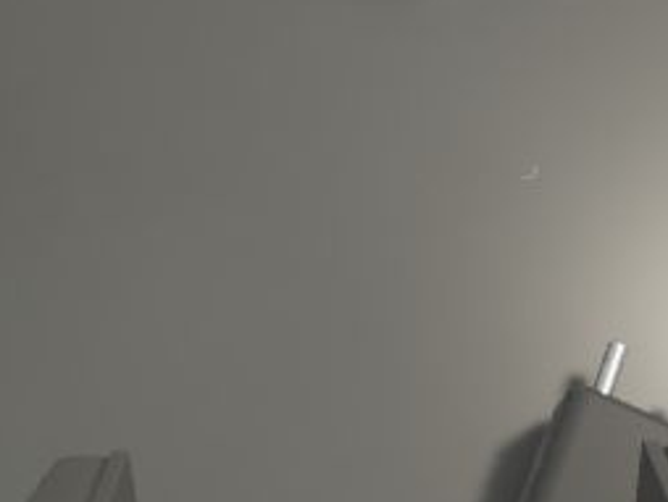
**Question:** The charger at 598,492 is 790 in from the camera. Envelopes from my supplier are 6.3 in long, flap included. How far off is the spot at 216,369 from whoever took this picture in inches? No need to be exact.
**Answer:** I'd say 9 in.

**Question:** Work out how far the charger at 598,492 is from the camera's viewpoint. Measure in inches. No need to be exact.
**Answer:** That 790 in doesn't fit this picture. I'd estimate 7 in.

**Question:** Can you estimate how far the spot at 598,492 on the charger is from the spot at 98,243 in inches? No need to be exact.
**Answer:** ~5 in

